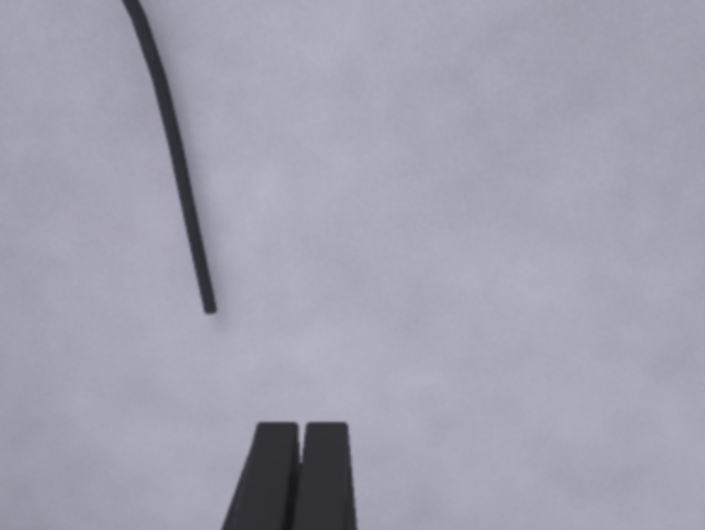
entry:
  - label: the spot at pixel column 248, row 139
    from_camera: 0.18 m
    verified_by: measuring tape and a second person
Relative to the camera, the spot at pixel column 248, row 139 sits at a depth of 0.18 m.
